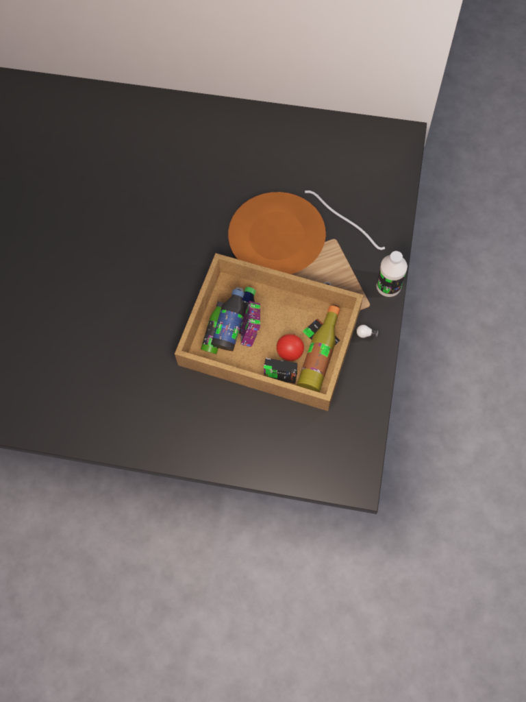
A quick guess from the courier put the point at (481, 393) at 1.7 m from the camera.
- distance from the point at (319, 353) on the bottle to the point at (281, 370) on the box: 0.11 m
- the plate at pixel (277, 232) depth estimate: 2.19 m
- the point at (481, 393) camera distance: 2.8 m
